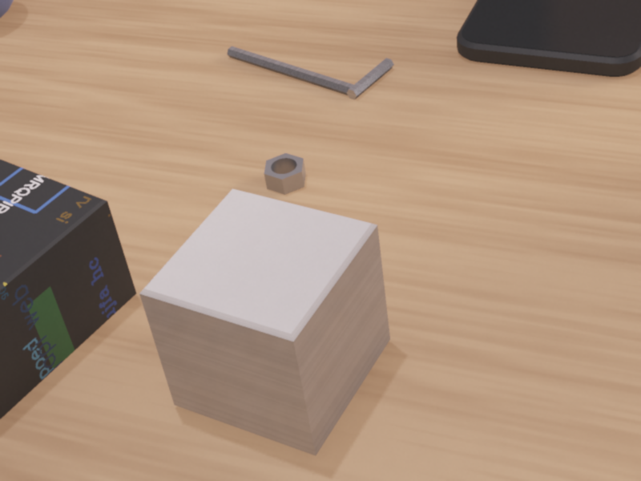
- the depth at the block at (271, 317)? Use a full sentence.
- Measured from the camera, the block at (271, 317) is 25.8 centimetres away.
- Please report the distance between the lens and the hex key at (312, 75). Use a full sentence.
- The hex key at (312, 75) has a depth from the camera of 41.4 centimetres.
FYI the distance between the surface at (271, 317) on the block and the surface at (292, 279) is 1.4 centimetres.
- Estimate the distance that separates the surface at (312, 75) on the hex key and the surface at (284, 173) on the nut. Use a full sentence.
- The distance from the surface at (312, 75) on the hex key to the surface at (284, 173) on the nut is 5.7 centimetres.
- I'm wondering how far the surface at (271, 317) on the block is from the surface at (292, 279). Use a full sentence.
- The Euclidean distance from the surface at (271, 317) on the block to the surface at (292, 279) measures 1.4 centimetres.
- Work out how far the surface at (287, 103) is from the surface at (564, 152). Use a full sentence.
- Between the surface at (287, 103) and the surface at (564, 152), the distance is 10.8 centimetres.
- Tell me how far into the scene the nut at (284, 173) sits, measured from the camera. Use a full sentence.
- Measured from the camera, the nut at (284, 173) is 38.3 centimetres away.
